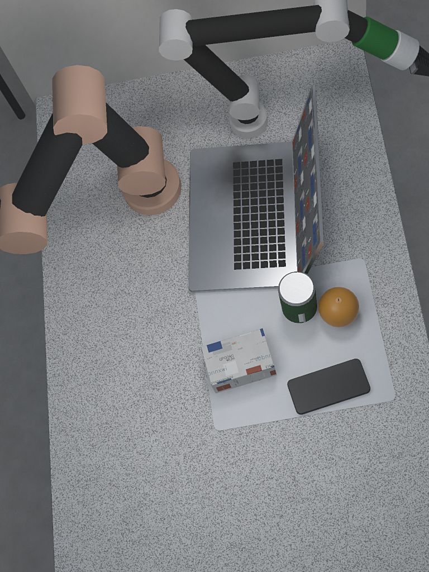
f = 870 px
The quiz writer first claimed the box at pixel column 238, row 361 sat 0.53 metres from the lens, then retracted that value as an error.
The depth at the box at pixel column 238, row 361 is 1.74 metres.
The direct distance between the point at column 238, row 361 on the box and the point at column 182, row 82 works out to 0.74 metres.
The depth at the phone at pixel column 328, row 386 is 1.75 metres.
